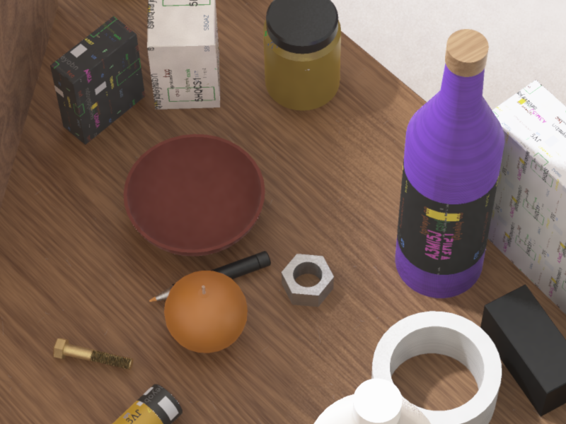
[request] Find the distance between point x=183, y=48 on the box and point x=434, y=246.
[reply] 0.29 m
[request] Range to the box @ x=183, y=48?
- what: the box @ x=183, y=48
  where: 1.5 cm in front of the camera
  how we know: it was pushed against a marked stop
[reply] I think there's been a mix-up: it looks like 1.46 m, not 1.5 cm.
